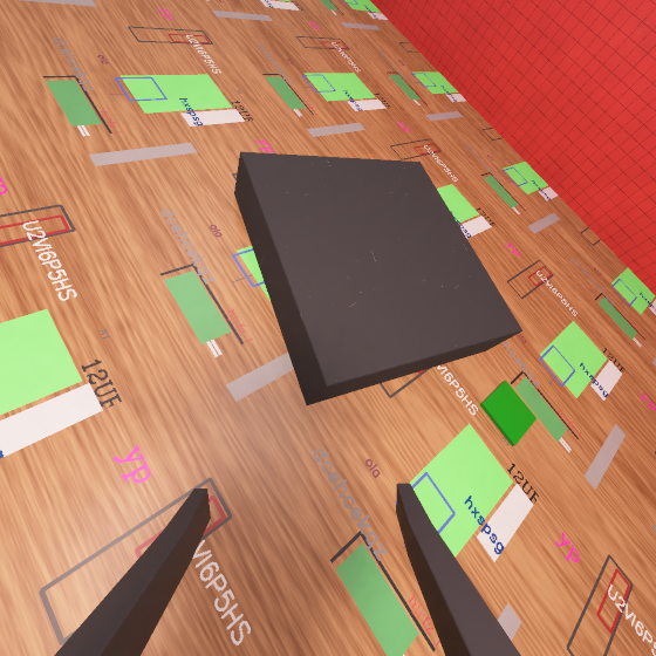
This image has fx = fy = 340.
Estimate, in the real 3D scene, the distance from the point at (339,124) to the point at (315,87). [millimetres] 87
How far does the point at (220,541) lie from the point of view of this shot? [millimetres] 238
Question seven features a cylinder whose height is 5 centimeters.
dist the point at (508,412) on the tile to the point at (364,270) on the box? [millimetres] 222
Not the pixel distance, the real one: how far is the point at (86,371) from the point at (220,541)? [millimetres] 158
